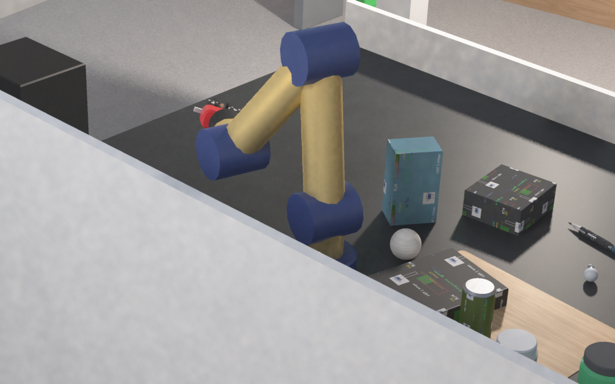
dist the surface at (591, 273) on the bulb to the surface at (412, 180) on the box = 0.37 m
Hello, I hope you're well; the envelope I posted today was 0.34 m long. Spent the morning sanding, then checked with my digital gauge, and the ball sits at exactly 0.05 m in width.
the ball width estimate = 0.05 m
